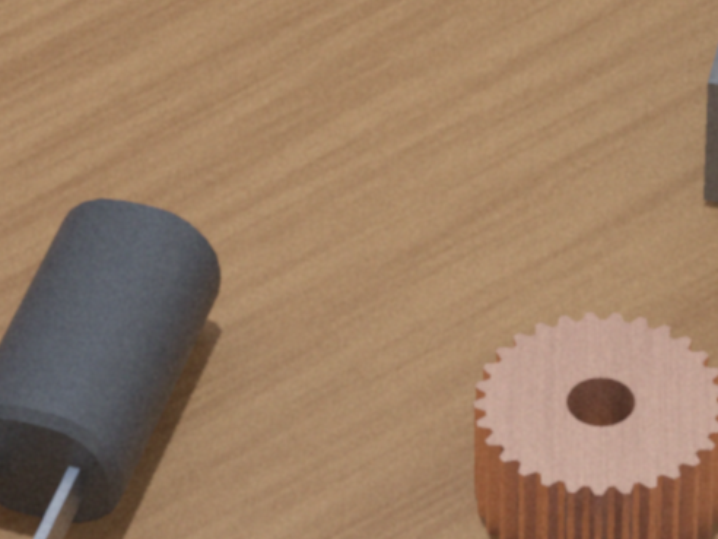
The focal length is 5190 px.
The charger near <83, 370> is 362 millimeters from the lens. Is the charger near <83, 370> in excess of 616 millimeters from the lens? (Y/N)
N

